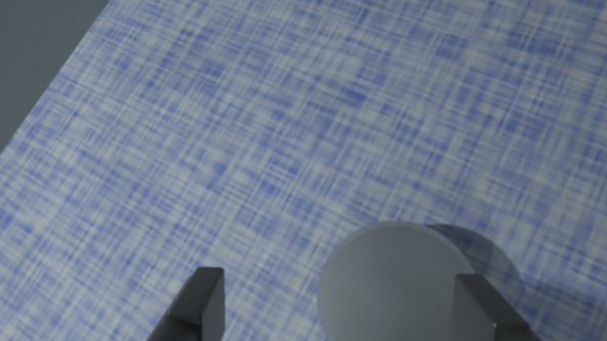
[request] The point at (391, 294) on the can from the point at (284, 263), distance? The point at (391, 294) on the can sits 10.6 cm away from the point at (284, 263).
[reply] 10.6 cm.
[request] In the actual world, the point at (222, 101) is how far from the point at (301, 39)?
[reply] Approx. 10.3 cm.
